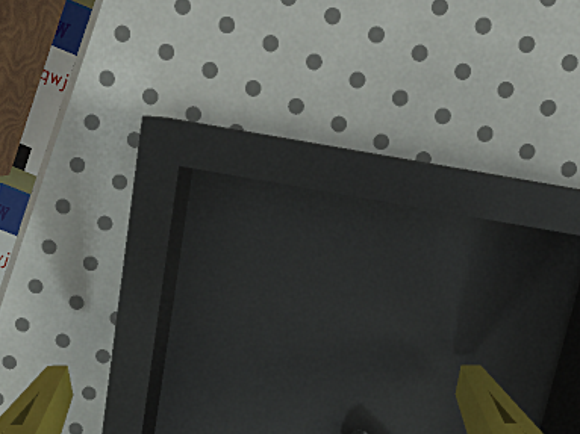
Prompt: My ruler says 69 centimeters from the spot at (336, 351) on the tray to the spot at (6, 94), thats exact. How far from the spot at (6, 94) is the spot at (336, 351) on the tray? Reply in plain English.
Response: It's 69 centimeters, as stated.

